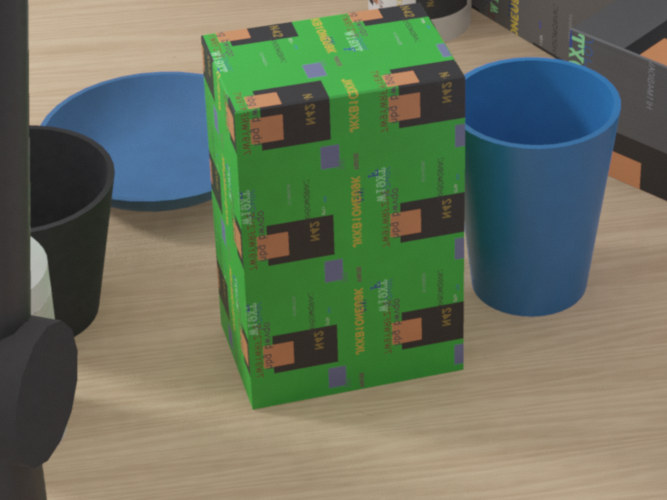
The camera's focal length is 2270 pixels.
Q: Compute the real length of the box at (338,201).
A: Approximately 17.2 cm.
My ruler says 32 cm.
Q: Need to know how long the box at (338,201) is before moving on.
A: Based on your figure, 32 cm.
